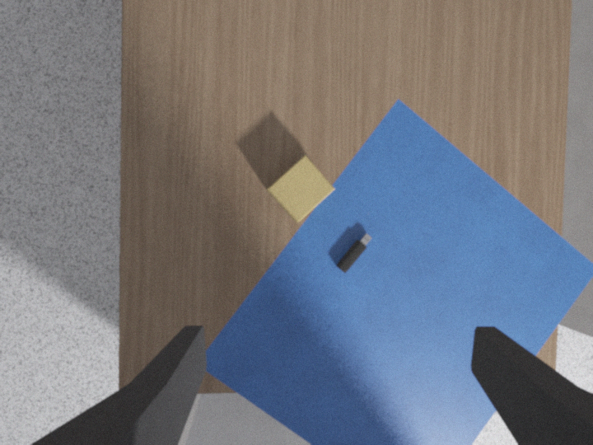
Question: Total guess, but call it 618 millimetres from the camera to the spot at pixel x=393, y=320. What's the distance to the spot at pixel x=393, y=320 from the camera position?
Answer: 442 millimetres

